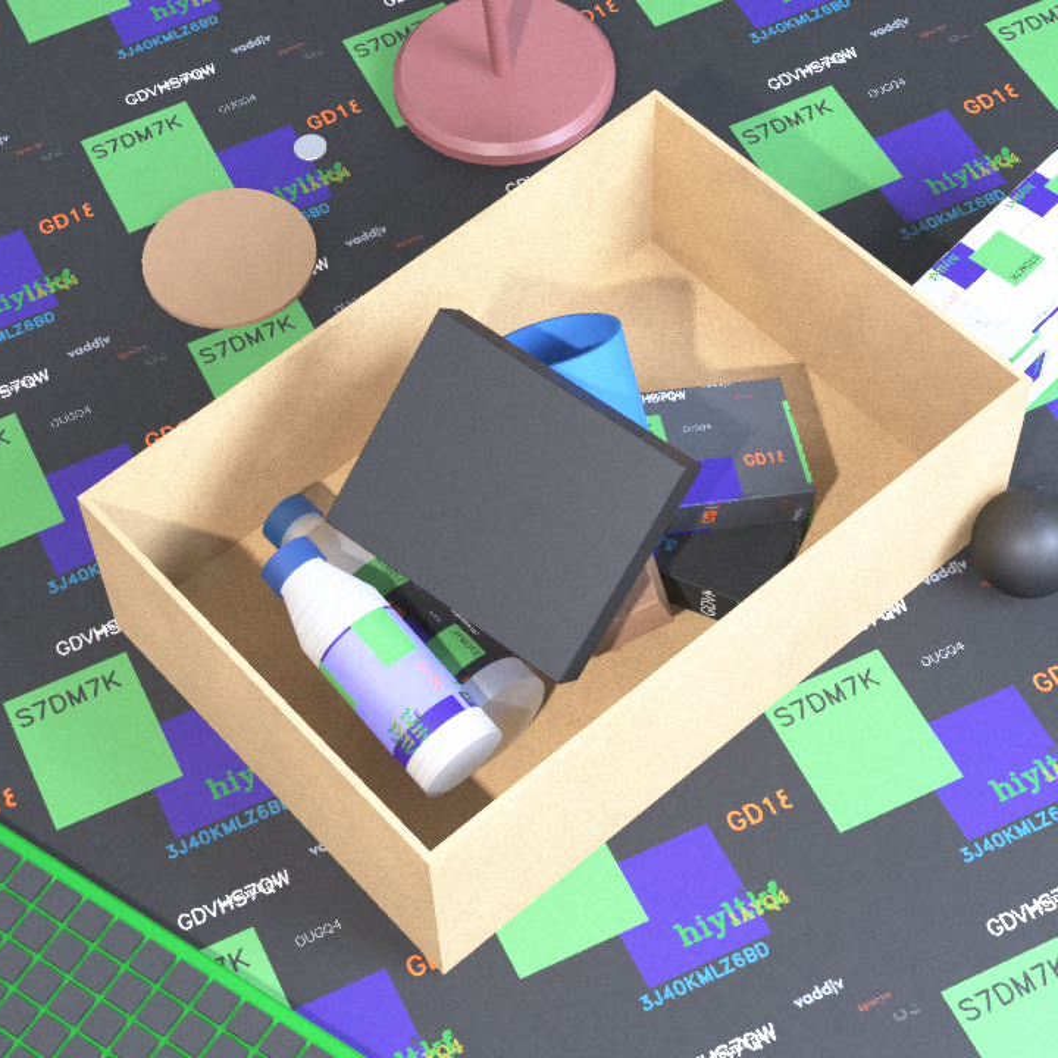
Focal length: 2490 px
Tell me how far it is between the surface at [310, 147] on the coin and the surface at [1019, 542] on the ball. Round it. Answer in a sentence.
The segment joining the surface at [310, 147] on the coin and the surface at [1019, 542] on the ball has a length of 49 cm.
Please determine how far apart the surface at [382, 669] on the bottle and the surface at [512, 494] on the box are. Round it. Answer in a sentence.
The vector from the surface at [382, 669] on the bottle to the surface at [512, 494] on the box has a length of 10 cm.
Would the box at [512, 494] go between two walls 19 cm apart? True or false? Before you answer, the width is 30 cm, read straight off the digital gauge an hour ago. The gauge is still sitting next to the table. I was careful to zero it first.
False.
